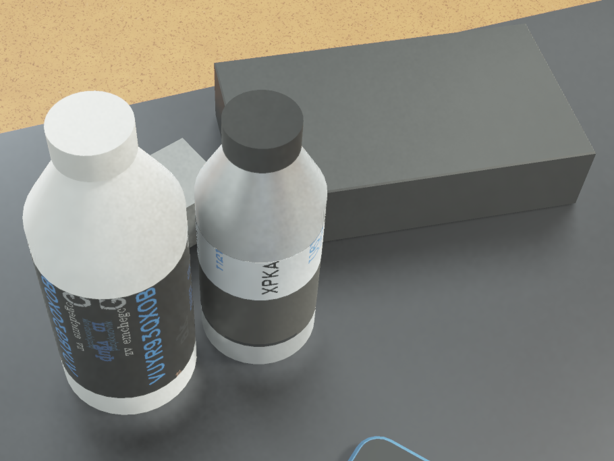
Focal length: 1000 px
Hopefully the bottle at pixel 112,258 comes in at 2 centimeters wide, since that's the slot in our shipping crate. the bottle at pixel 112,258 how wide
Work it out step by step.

Depth ~ 36.9 cm
Edge pixels: (36, 272), (187, 231)
Size in the image = sqrt((187 - 36)**2 + (272 - 231)**2) = 156 px
Real size = depth * size in the image / focal length = 36.9 * 156 / 1000 = 5.8 cm
